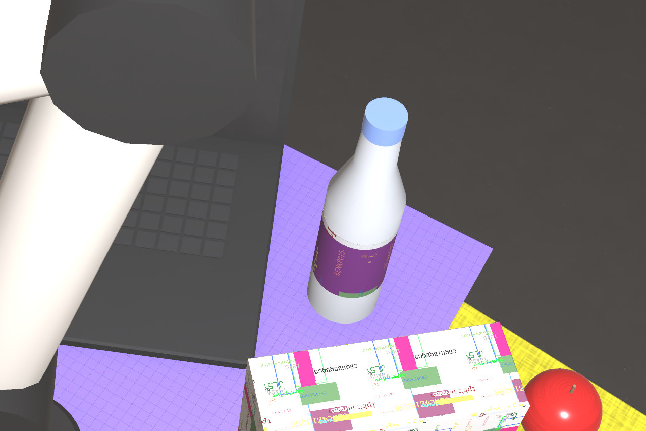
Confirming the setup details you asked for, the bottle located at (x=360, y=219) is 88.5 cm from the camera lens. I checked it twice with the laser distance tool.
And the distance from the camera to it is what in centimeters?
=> 88.5
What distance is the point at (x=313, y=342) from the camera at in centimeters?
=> 98.5
